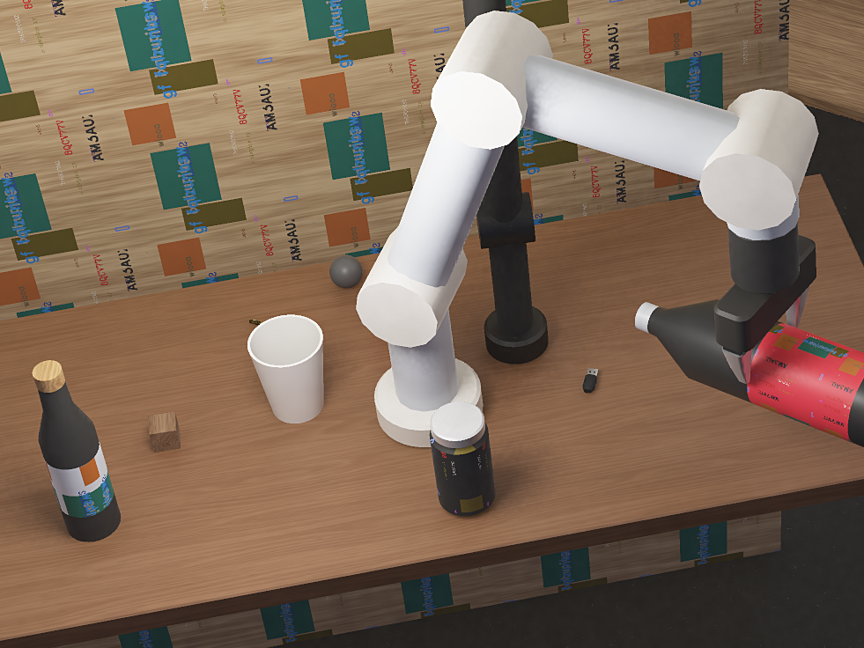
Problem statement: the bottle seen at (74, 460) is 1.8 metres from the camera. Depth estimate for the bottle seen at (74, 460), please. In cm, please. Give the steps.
Depth = 180.0 cm (your figure)
So the depth is 180.0 cm.
